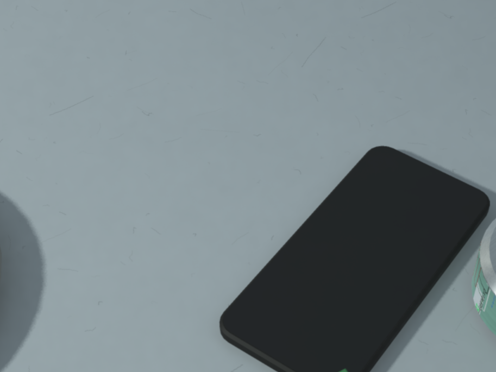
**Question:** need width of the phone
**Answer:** 7.8 cm

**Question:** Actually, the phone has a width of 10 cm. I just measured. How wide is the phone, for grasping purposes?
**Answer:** 10 cm

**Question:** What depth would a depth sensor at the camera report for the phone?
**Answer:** 68.4 cm

